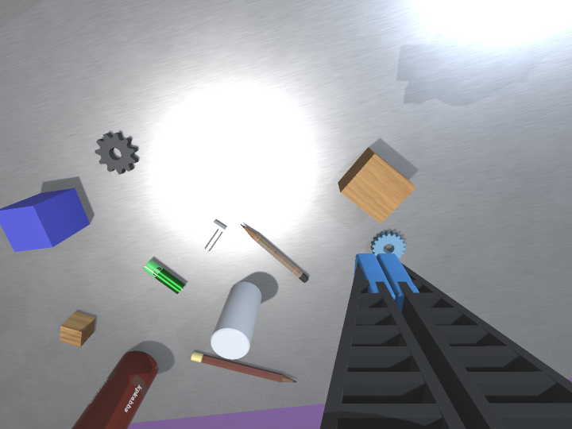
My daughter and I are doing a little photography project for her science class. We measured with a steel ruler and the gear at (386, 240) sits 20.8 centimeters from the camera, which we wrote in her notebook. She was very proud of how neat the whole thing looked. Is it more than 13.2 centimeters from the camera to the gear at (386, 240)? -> Yes.
